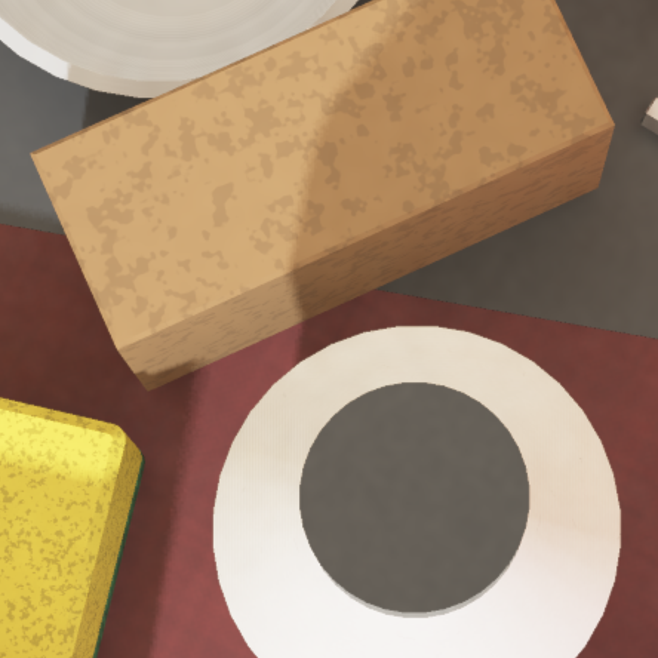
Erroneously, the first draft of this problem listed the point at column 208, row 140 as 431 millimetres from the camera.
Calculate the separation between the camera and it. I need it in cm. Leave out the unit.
52.8
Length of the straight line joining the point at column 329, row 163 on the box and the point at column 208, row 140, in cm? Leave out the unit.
2.1
